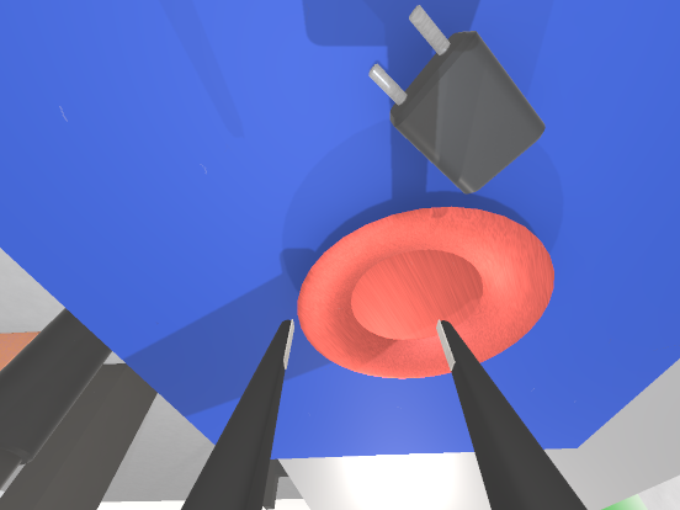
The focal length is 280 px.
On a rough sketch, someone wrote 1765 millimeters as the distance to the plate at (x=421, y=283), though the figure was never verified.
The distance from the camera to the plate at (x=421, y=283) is 167 millimeters.
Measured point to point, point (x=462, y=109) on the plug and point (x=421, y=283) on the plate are 99 millimeters apart.
